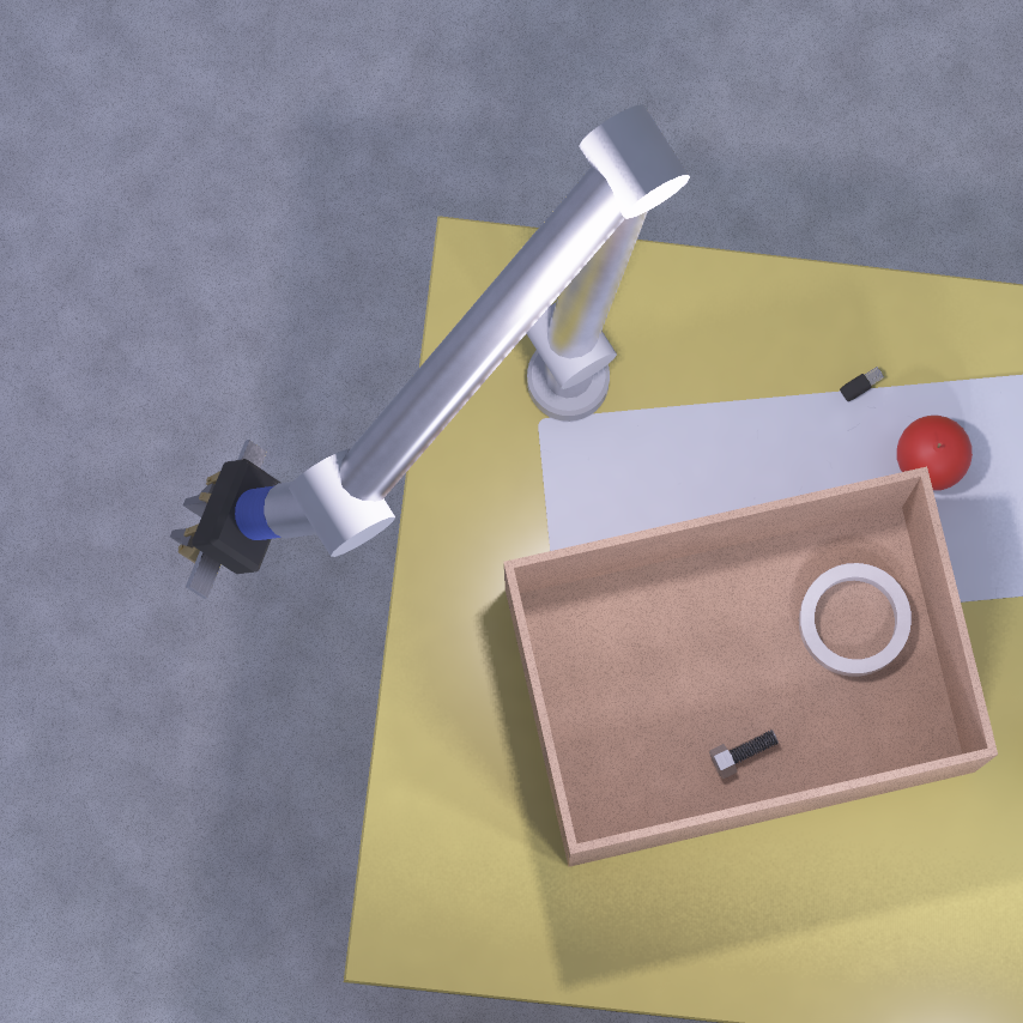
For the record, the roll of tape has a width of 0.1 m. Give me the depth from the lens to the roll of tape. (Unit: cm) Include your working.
True span ≈ 10.0 cm (from the question)
Opposite edges: (815, 659), (894, 579)
Apparent span = √((894 − 815)² + (659 − 579)²) = 112 px
Focal length ≈ 3620 px
Depth = focal length × true span ÷ apparent span = 3620 × 10.0 ÷ 112 = 323.2 cm
